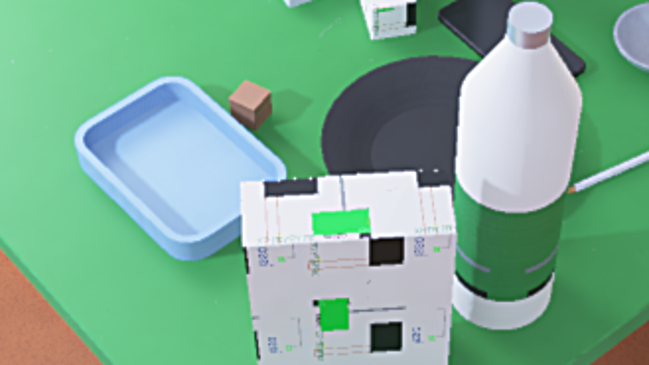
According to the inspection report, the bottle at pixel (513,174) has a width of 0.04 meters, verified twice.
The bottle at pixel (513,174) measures 0.04 meters across.
